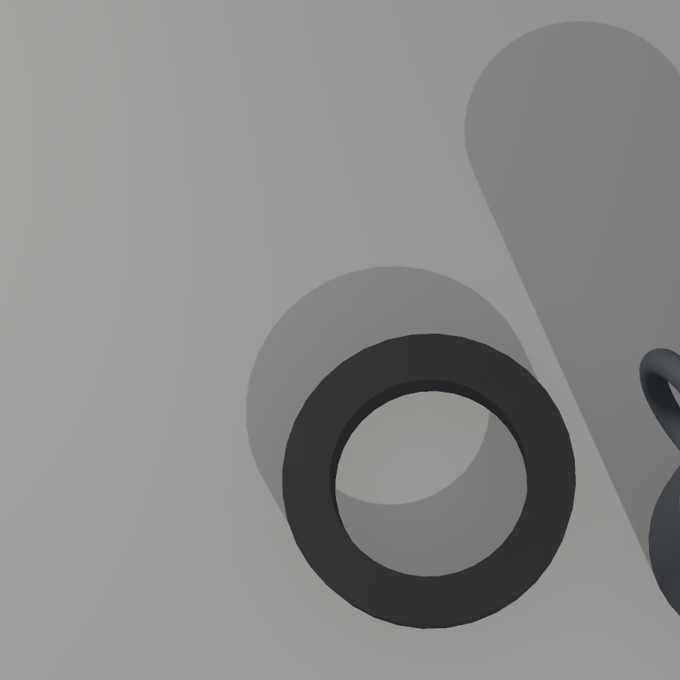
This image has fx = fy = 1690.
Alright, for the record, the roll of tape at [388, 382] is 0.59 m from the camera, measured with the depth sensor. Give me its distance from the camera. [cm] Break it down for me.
Depth: about 59.0 cm (from the question)
Answer: 59.0 cm
